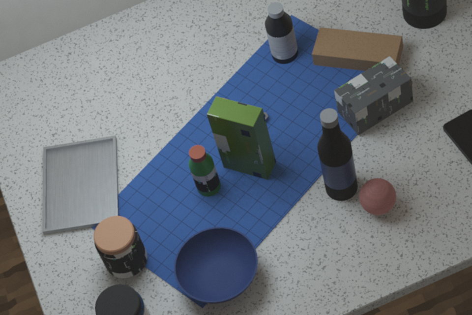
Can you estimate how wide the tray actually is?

Close to 0.5 feet.

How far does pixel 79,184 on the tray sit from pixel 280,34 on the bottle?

Just about 1.6 feet.

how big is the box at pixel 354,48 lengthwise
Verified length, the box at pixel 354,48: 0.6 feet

0.6 feet, as you mentioned.

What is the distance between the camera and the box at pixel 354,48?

It's 8.5 feet away.

